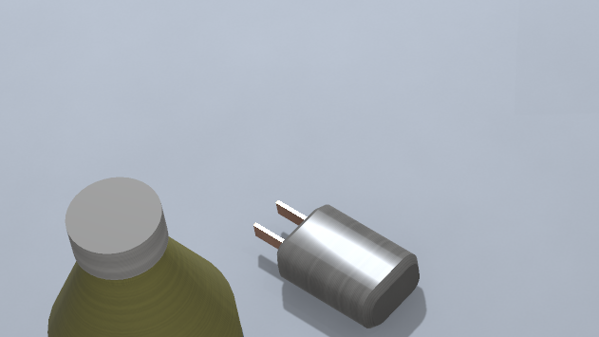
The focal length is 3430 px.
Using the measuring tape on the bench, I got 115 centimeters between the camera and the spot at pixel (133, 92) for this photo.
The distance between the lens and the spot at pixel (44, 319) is 109 centimeters.
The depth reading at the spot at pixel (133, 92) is 115 centimeters.
